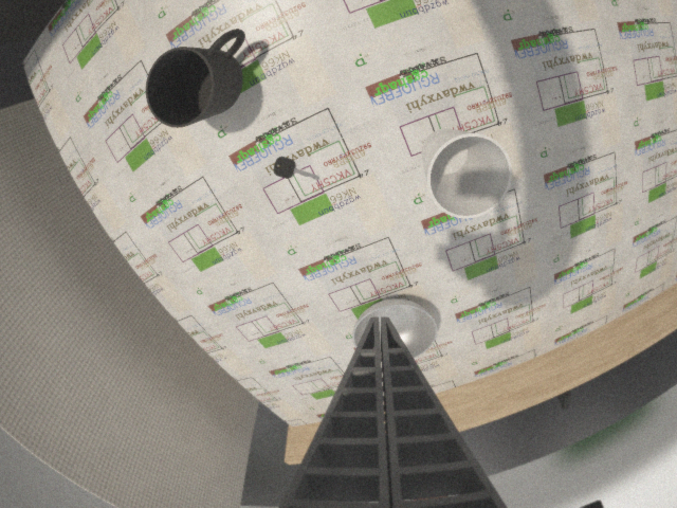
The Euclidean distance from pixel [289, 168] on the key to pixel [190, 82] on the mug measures 17.3 centimetres.
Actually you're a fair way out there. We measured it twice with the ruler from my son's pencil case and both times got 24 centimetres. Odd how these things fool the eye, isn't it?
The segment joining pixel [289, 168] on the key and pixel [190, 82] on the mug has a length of 24 centimetres.
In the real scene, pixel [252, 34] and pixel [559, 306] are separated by 90.9 centimetres, point to point.
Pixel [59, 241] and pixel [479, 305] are 112.3 centimetres apart.
